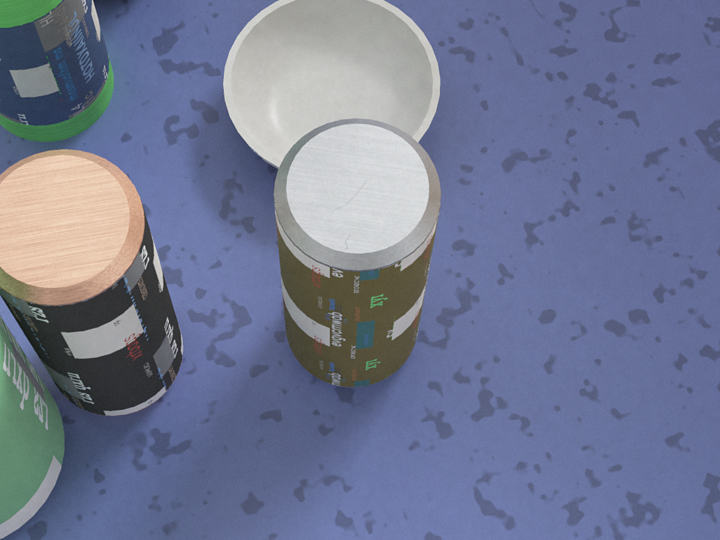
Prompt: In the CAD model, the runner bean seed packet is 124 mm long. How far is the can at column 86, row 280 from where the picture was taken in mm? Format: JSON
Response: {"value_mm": 432}

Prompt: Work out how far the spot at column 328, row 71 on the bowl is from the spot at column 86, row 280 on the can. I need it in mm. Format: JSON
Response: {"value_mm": 209}

